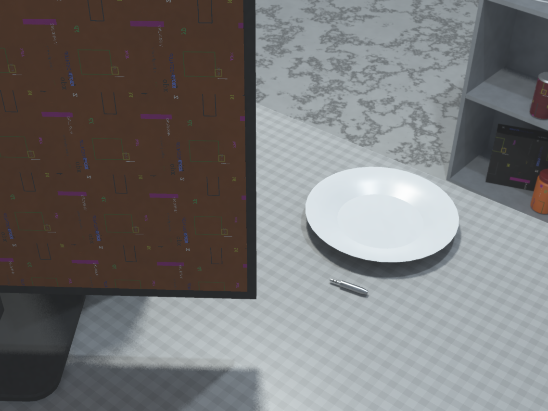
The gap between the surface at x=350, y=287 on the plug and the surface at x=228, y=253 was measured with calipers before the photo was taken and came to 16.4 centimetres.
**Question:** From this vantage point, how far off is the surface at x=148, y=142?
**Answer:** About 53.8 centimetres.

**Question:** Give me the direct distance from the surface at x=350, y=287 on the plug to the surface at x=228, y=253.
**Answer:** 16.4 centimetres.

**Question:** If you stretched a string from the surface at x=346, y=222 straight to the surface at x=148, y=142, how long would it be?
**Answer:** About 31.2 centimetres.

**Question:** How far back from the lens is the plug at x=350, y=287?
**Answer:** About 71.9 centimetres.

